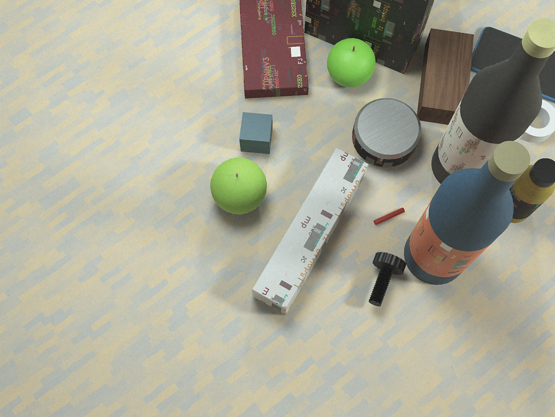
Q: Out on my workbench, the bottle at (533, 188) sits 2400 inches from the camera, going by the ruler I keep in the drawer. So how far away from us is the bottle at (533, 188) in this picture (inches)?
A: Roughly 30.9 inches. The 2400 inches figure must have the wrong number or unit.
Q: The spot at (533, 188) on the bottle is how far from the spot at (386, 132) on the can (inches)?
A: 7.5 inches
